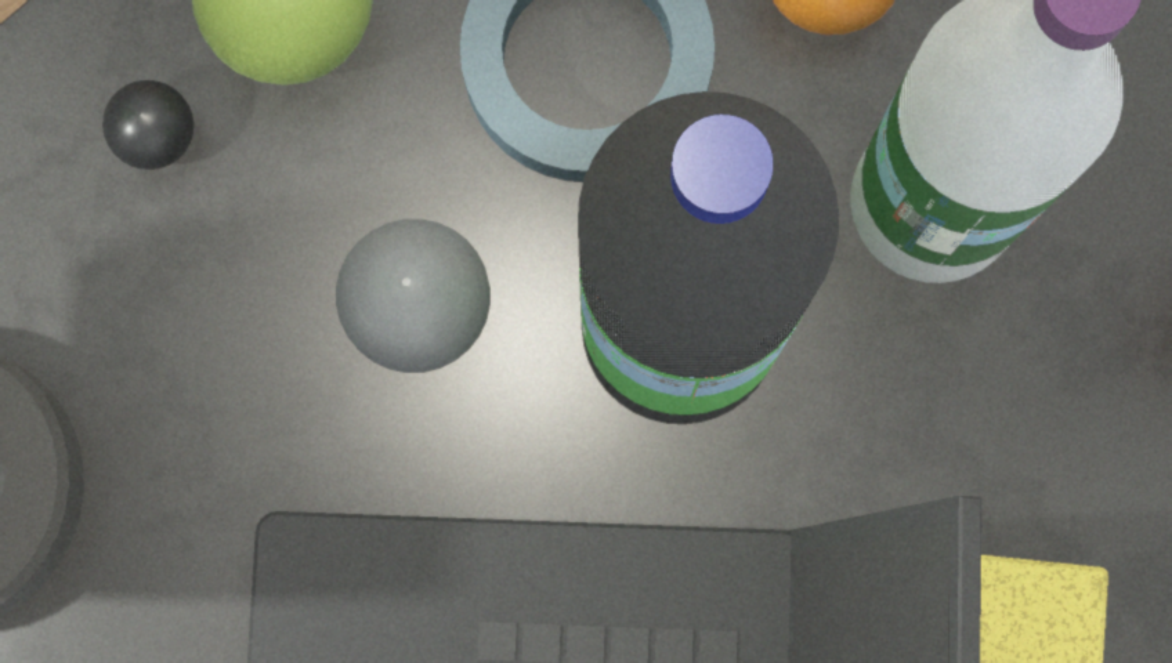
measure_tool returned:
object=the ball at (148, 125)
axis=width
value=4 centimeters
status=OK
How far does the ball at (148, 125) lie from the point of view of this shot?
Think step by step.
Physical size ≈ 4.0 cm (as stated)
Opposite edges: (102, 125), (192, 125)
Apparent size = 192 - 102 = 90 px
Focal length ≈ 2090 px
Distance = focal length · physical size / apparent size = 2090 · 4.0 / 90 = 92.9 cm
